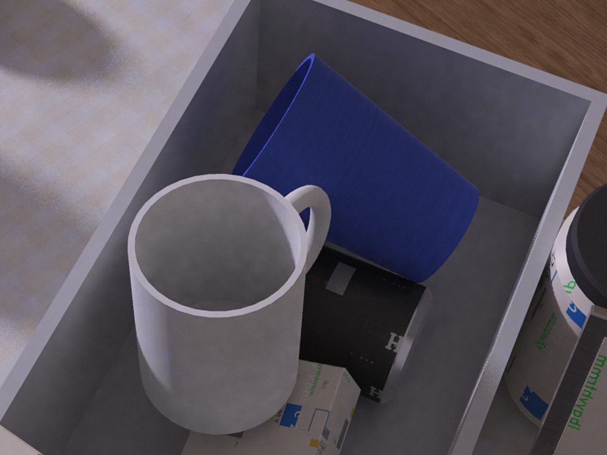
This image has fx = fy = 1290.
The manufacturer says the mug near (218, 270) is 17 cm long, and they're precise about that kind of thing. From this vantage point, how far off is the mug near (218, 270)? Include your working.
Real size ≈ 17.0 cm (given)
Endpoints: (202, 432), (236, 176)
Size in pixels = √((236 - 202)² + (432 - 176)²) = 258 px
Distance from the camera = focal length · real size / size in pixels = 1290 · 17.0 / 258 = 85.0 cm
